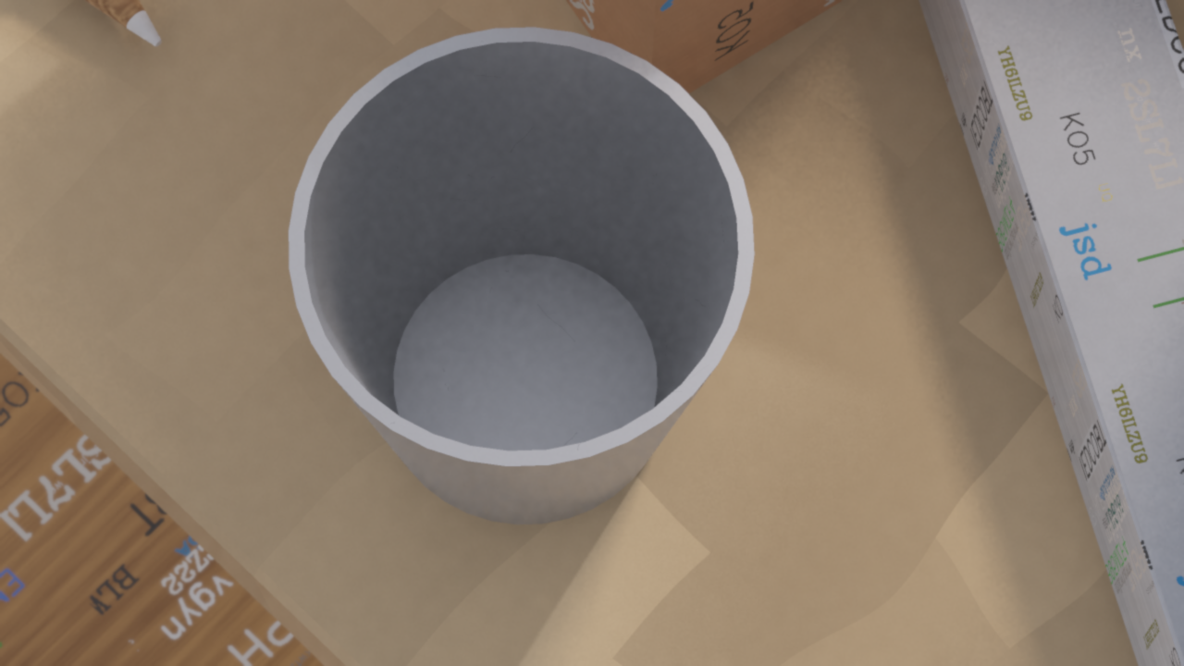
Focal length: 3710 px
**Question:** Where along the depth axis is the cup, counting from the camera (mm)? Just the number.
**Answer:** 797

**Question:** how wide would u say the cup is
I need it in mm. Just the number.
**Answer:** 89

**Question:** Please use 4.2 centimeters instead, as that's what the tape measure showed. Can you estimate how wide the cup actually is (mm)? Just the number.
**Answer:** 42

